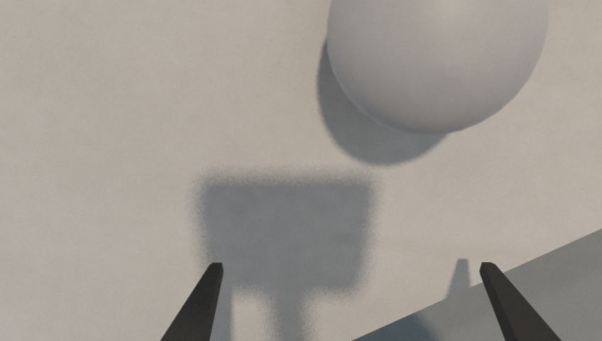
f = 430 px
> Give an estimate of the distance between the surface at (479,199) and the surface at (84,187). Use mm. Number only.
123
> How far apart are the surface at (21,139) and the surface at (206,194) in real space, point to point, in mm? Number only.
57
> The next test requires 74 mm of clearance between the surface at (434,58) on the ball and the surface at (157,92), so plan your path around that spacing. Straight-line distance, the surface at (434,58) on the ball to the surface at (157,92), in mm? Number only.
78
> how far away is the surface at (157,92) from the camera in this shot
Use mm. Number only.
117
